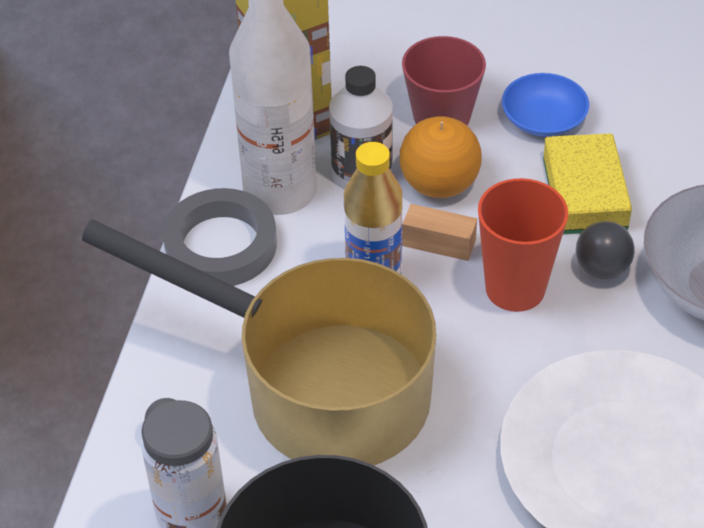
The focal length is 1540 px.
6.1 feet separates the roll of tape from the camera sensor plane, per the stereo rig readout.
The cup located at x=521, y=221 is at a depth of 5.8 feet.
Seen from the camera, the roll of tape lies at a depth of 6.1 feet.
